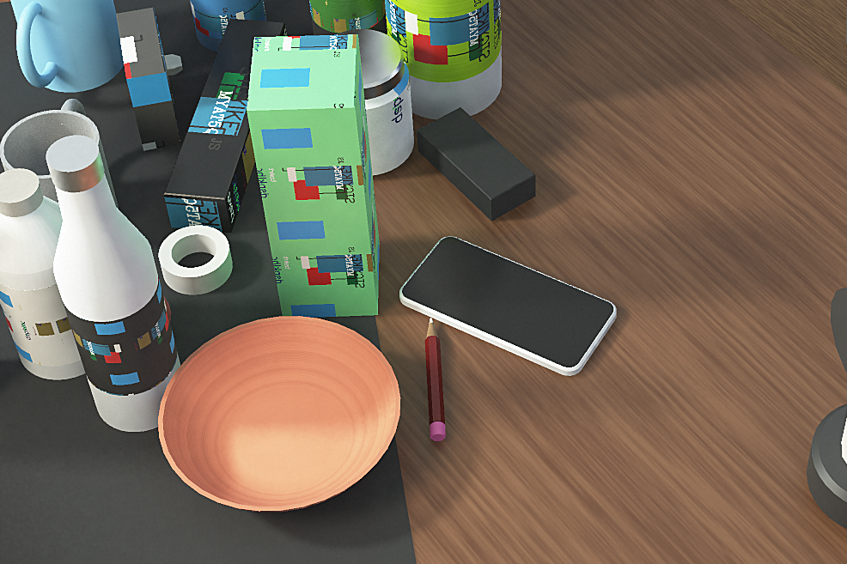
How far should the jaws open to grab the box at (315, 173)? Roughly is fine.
7 centimetres
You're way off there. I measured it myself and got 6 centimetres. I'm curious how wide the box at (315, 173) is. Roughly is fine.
6 centimetres
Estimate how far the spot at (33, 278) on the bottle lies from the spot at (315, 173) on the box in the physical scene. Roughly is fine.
16 centimetres
